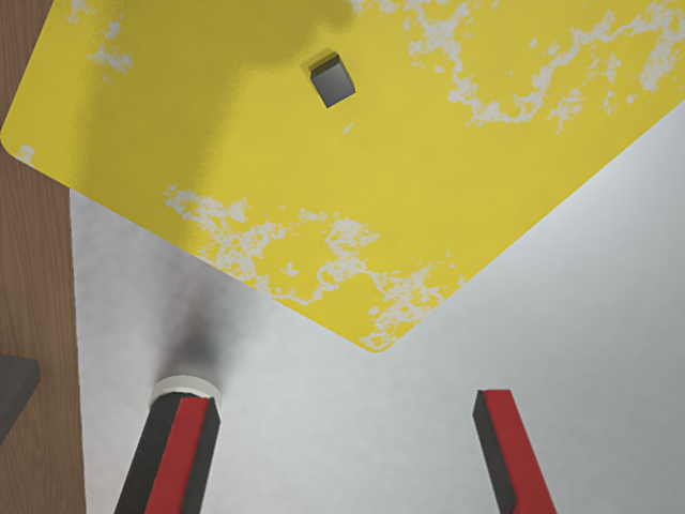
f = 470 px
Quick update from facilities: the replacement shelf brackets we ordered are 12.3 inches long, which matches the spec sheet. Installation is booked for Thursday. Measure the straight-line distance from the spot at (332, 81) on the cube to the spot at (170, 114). 5.6 inches
